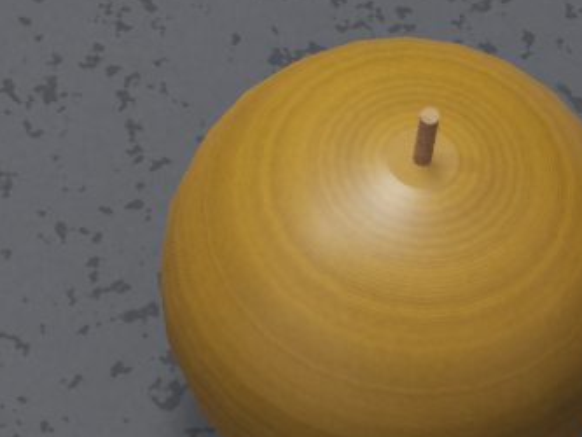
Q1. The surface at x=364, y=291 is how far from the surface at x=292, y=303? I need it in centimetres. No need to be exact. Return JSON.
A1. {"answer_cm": 1}

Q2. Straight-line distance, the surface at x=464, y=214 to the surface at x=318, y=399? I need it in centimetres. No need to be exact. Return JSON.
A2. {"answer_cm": 3}

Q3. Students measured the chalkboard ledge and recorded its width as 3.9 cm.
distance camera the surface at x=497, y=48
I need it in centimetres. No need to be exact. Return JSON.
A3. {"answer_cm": 52}

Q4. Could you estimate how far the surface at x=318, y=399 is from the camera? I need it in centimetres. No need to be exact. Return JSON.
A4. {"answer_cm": 43}

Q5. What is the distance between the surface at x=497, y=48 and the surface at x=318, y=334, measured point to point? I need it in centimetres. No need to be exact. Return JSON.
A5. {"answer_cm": 10}

